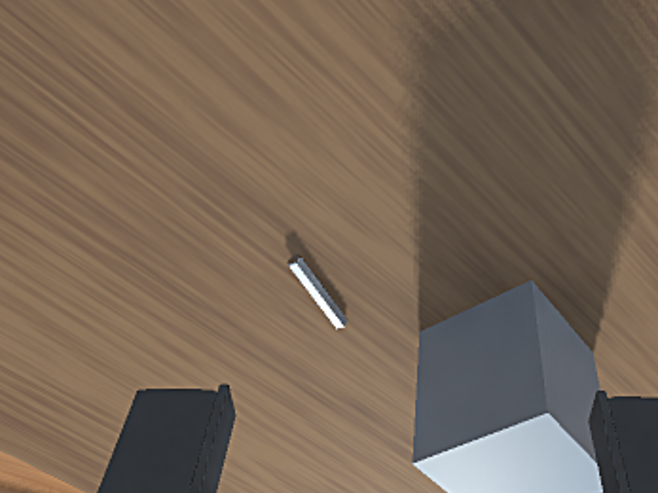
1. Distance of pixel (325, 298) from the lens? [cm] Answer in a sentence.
The depth is 23.8 cm.
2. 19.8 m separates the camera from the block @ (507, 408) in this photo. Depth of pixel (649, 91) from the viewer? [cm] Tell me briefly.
Estimated at 17.6 cm.
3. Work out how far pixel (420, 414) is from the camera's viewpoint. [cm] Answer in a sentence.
It's roughly 22.1 cm from the lens.
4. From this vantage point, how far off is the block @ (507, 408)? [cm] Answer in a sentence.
About 19.8 cm, going by the photo. Is 19.8 m a typo?
